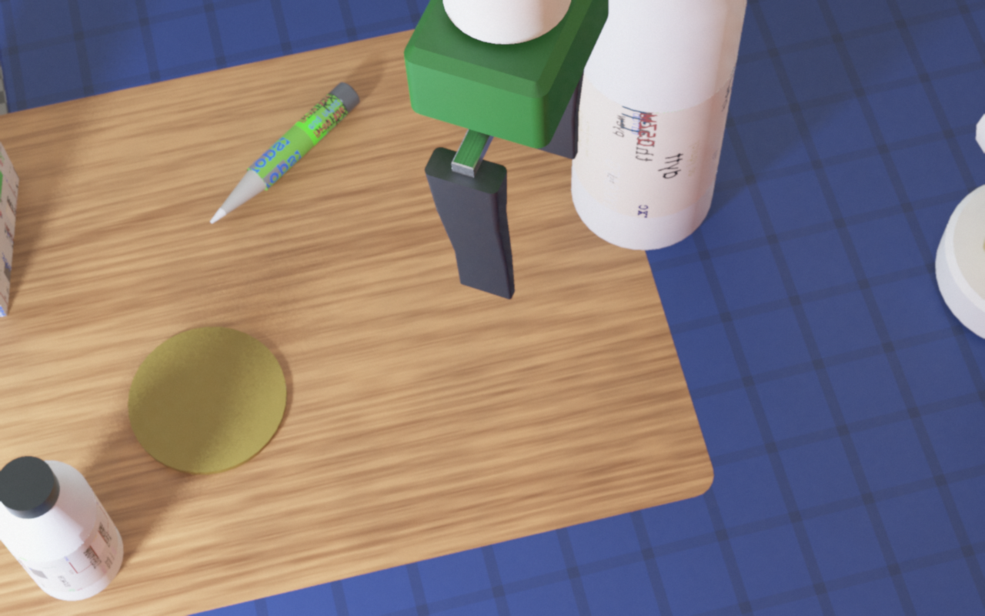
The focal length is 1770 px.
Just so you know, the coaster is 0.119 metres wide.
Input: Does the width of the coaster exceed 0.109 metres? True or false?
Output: True.
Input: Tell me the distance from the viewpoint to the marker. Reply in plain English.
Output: 1.414 metres.
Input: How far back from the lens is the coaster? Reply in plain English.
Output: That's 1.336 metres.
